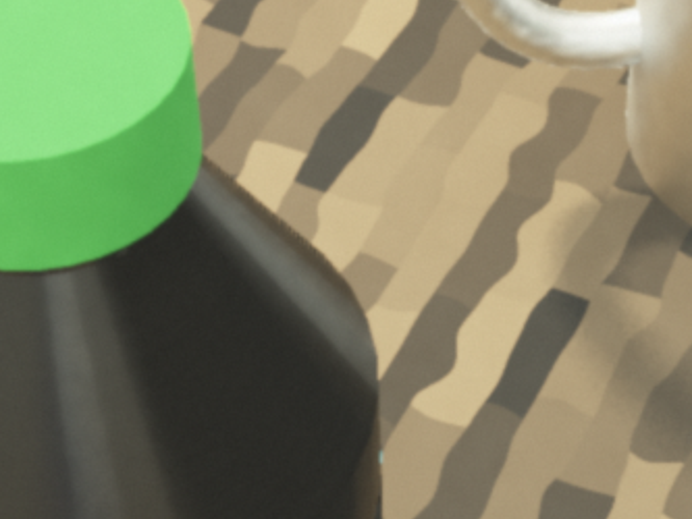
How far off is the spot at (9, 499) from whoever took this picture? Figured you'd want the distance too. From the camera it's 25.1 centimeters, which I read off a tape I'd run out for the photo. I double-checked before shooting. 25.1 centimeters
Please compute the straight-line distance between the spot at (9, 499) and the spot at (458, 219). 24.6 centimeters
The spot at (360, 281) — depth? 47.3 centimeters
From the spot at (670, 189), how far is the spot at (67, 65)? 26.6 centimeters
